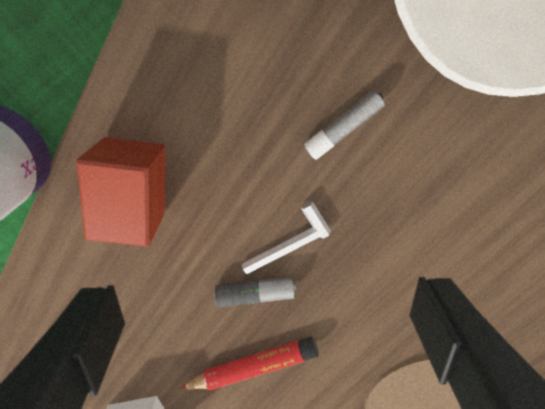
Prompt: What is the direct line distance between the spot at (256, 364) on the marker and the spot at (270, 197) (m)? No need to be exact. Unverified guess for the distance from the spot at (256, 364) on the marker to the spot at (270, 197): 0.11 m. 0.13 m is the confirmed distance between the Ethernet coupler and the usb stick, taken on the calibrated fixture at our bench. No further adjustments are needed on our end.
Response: roughly 0.13 m

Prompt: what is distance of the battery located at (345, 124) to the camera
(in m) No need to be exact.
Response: roughly 0.19 m

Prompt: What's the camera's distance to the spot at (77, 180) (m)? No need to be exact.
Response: roughly 0.21 m

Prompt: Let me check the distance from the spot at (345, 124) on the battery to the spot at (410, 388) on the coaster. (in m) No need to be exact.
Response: roughly 0.23 m

